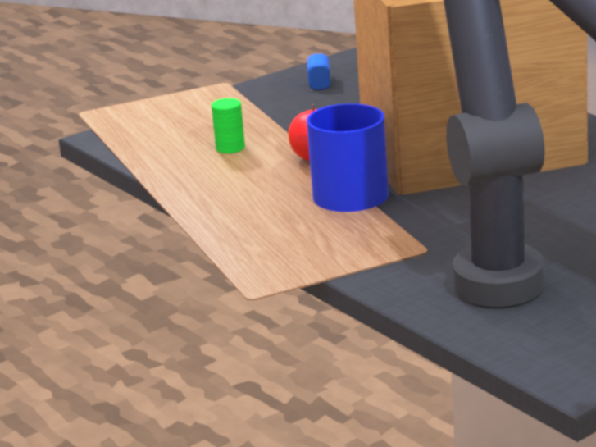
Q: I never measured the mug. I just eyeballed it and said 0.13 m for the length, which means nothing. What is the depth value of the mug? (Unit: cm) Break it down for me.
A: True span ≈ 13.5 cm
Edge pixels: (344, 103), (350, 211)
Span in pixels = √((350 − 344)² + (211 − 103)²) = 108 px
Focal length ≈ 1640 px
Depth = focal length × true span / span in pixels = 1640 × 13.5 / 108 = 205.0 cm
